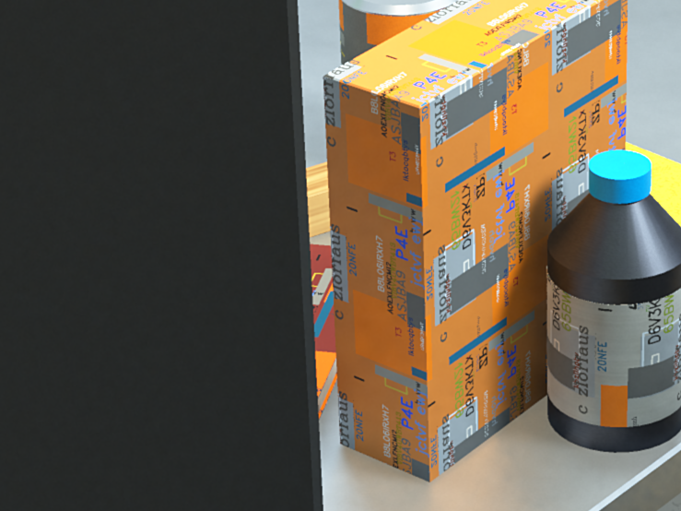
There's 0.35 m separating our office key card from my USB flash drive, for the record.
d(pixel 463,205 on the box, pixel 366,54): 0.08 m.
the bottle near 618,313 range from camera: 1.28 m.
